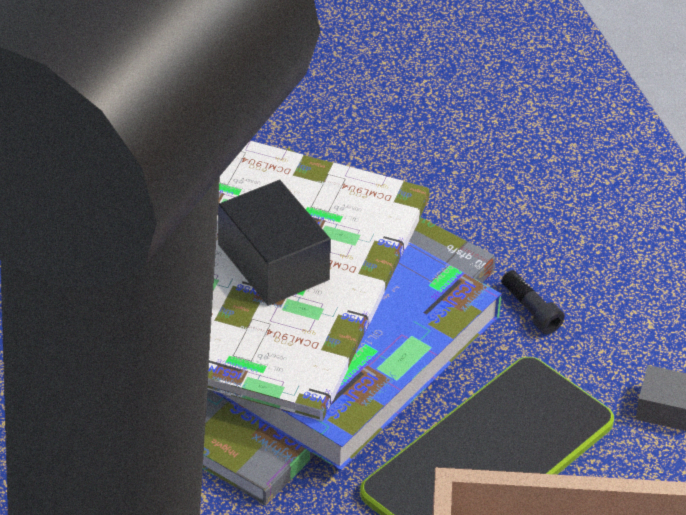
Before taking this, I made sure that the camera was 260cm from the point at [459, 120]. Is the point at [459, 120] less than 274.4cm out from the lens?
Yes
